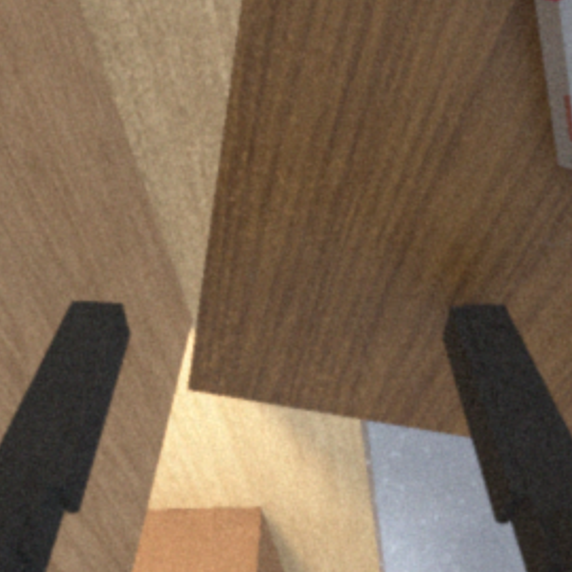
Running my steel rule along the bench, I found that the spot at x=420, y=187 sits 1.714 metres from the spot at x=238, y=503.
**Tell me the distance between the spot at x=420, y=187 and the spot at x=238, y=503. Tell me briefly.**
1.714 metres

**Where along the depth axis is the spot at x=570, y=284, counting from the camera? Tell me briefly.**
0.139 metres from the camera.

